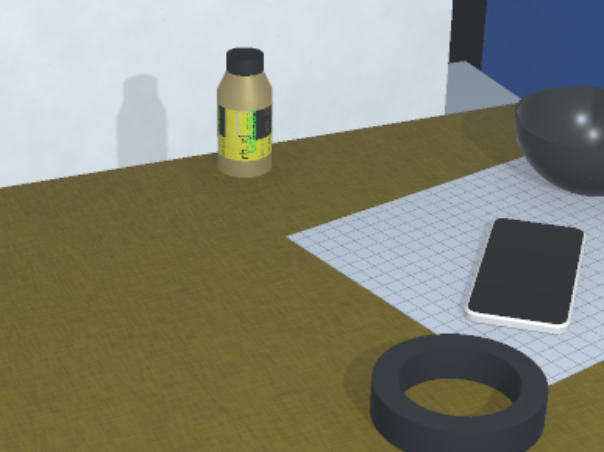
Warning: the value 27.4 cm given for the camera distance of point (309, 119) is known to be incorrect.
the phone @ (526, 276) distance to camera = 103.4 cm
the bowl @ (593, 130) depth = 122.9 cm
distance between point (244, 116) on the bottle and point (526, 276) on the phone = 27.2 cm
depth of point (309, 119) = 156.3 cm
